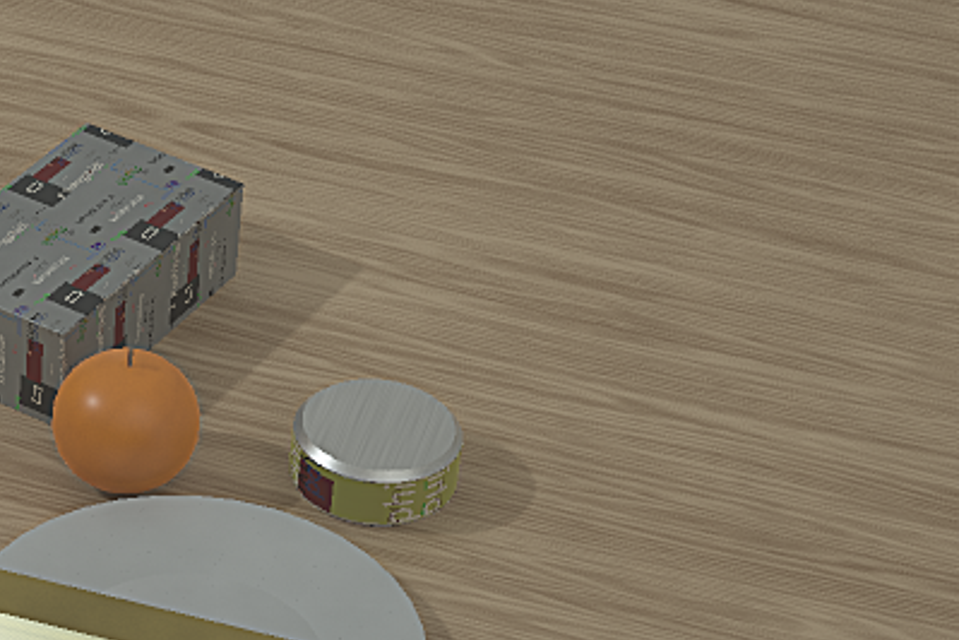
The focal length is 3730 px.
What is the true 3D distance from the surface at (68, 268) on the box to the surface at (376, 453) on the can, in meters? about 0.19 meters
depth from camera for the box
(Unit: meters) about 1.92 meters
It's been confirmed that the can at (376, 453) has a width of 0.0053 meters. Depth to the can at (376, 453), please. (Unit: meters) about 1.85 meters
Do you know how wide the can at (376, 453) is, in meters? That 0.0053 meters doesn't fit this picture. I'd estimate 0.08 meters.
